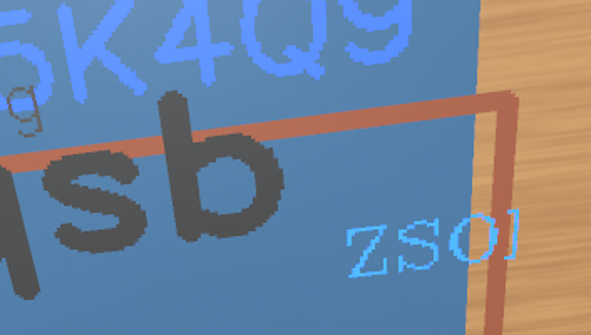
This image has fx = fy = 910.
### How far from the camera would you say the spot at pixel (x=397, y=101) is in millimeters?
115 mm

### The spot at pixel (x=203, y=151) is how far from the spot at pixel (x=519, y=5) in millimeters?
41 mm

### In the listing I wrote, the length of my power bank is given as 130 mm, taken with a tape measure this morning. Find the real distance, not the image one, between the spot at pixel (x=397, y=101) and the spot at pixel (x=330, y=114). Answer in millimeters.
8 mm

